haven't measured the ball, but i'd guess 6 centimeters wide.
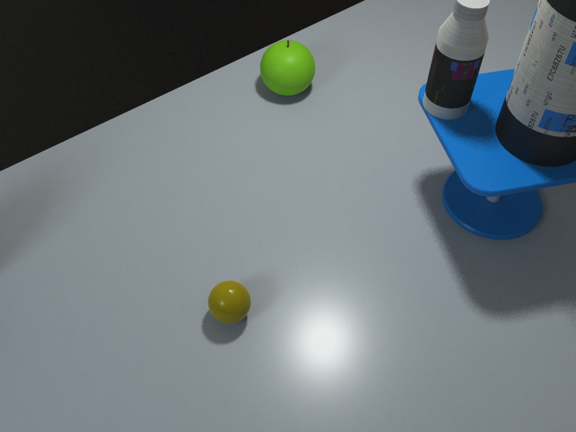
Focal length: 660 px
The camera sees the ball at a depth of 63 centimeters.
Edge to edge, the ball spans 4 centimeters.
